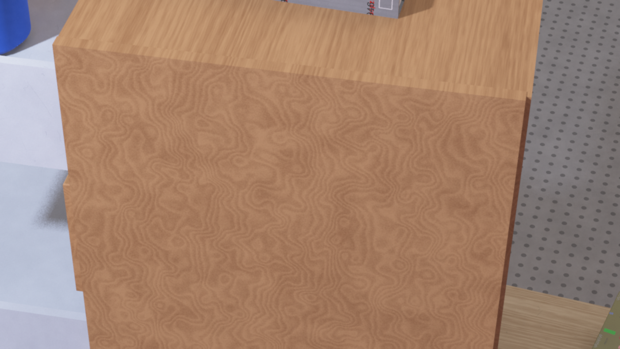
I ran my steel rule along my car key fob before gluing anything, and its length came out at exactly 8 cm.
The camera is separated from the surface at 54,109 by 103 cm.
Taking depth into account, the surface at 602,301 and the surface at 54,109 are 196 cm apart.
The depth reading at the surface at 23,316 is 117 cm.
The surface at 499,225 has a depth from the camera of 99 cm.
